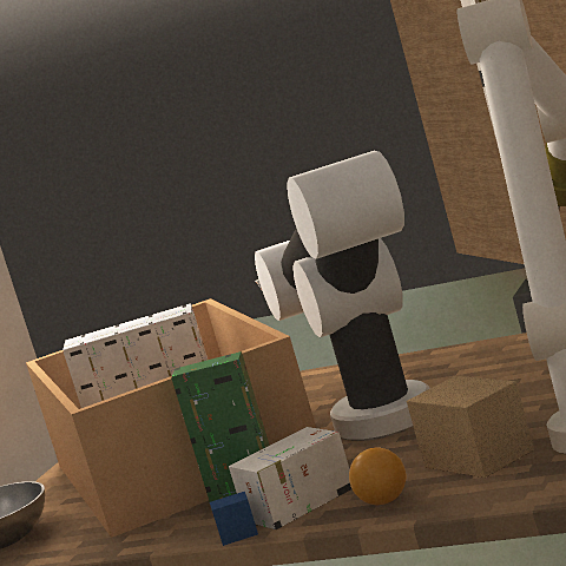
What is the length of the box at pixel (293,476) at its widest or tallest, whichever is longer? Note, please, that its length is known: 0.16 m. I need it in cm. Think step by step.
True size = 16.0 cm (given)
No estimate is needed, so the answer is 16.0 cm.
